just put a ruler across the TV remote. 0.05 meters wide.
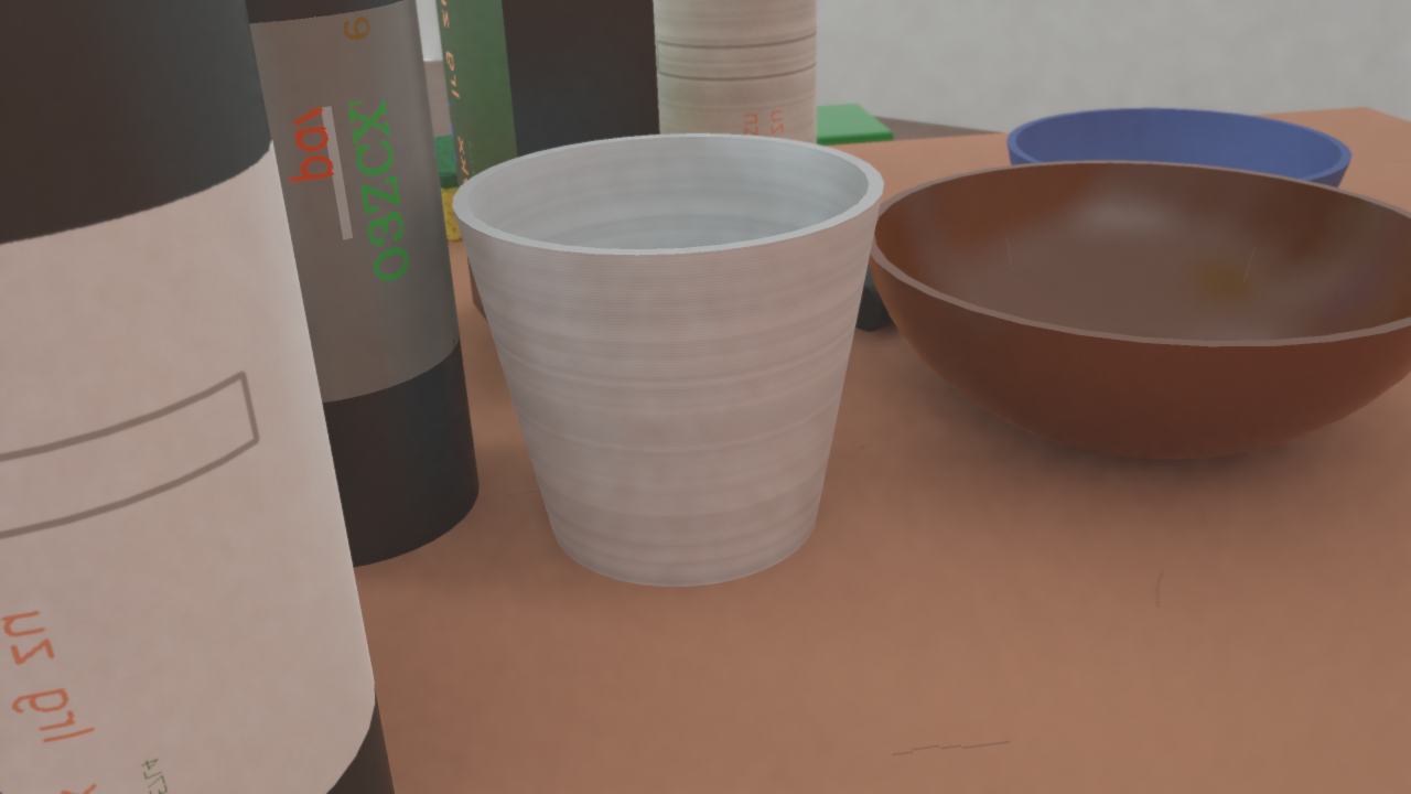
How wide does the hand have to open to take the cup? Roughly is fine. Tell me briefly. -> 0.07 meters
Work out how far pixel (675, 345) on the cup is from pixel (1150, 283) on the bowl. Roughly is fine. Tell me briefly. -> Straight line: 0.2 meters.
